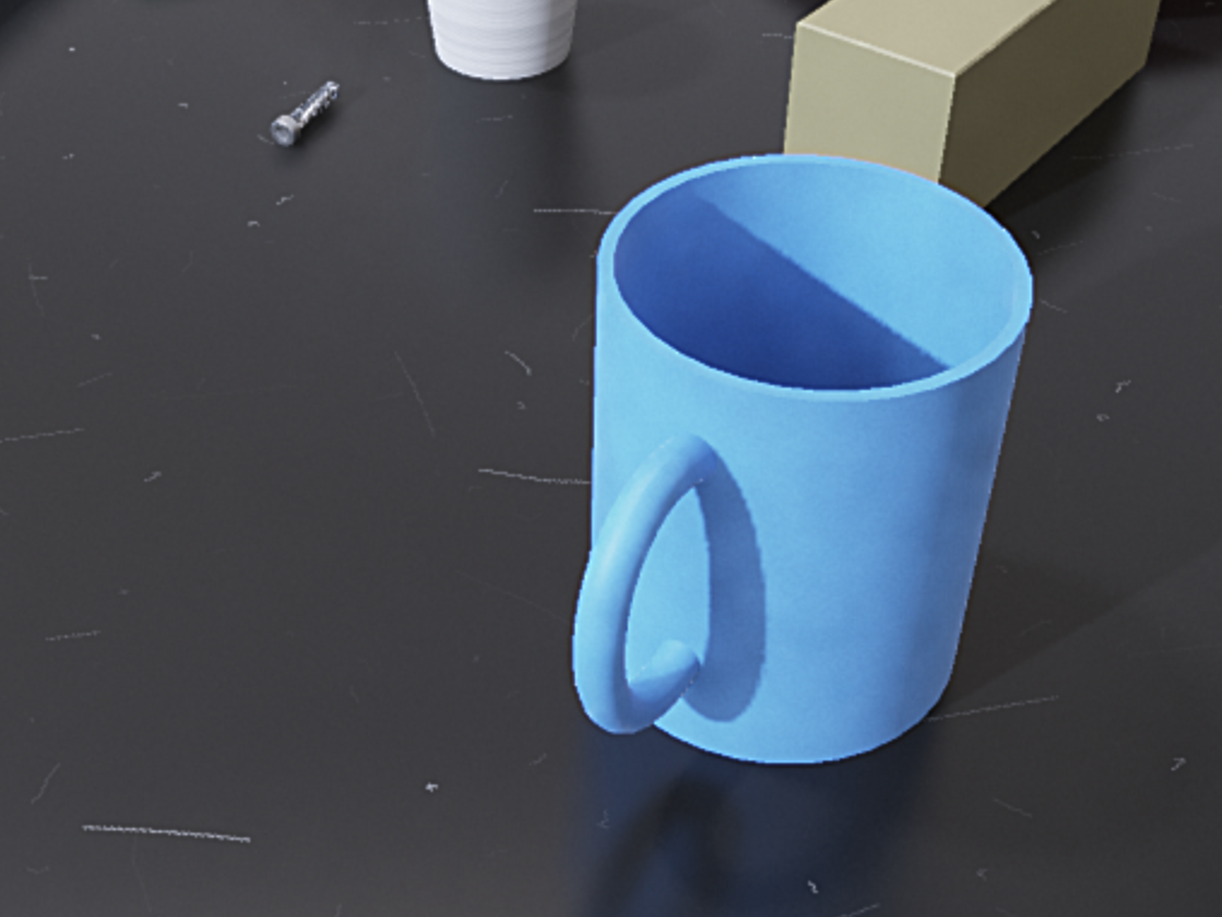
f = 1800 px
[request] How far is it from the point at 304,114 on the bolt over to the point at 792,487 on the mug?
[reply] about 0.306 m
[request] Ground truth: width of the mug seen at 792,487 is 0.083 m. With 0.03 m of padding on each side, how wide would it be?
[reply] 0.143 m
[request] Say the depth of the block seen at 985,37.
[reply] about 0.529 m
